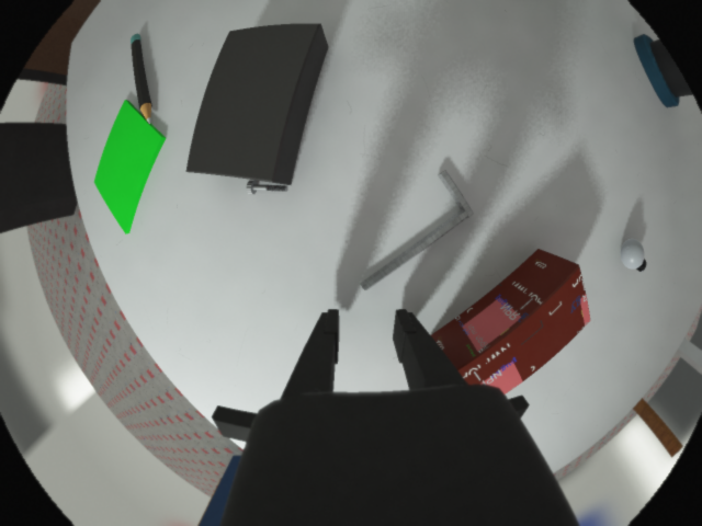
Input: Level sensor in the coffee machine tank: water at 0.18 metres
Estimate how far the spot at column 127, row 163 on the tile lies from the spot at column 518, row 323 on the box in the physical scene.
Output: 0.251 metres
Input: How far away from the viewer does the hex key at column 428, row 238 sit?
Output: 0.105 metres
